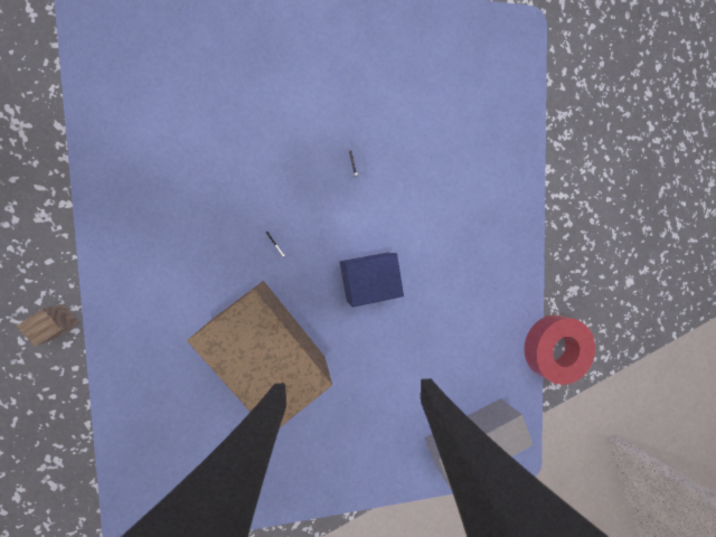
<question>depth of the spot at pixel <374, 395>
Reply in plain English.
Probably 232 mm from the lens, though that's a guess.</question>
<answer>Approximately 325 mm.</answer>
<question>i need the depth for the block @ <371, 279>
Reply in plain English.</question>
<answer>281 mm from the camera.</answer>
